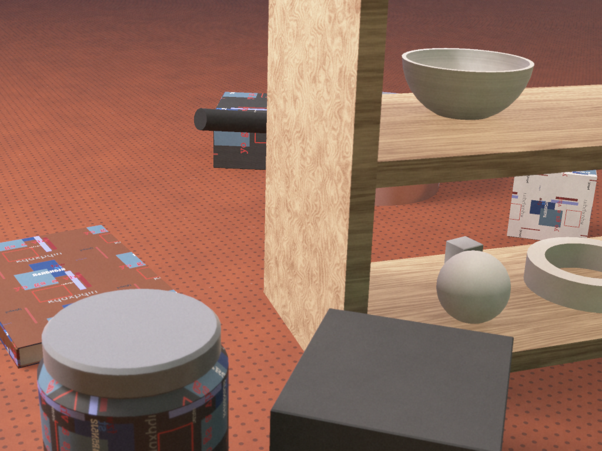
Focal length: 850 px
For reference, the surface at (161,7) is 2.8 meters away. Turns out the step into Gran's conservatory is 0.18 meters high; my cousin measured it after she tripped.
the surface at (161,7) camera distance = 2.8 meters.
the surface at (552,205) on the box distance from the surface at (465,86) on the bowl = 0.335 meters.
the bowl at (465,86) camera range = 0.667 meters.
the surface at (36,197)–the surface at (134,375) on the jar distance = 0.715 meters.
